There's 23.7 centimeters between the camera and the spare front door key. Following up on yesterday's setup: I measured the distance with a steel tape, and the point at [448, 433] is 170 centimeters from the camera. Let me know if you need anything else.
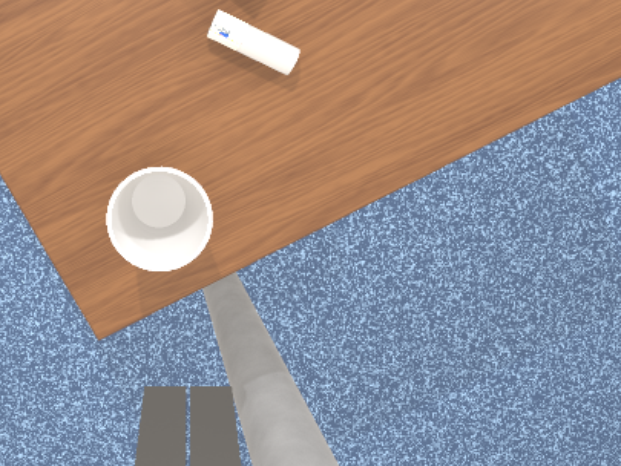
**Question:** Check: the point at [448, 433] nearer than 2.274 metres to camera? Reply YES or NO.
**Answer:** YES

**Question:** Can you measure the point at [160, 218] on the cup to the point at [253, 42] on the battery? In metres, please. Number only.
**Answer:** 0.158

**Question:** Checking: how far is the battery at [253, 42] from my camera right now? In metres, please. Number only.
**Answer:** 0.444

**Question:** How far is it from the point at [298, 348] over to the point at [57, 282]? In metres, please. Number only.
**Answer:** 0.653

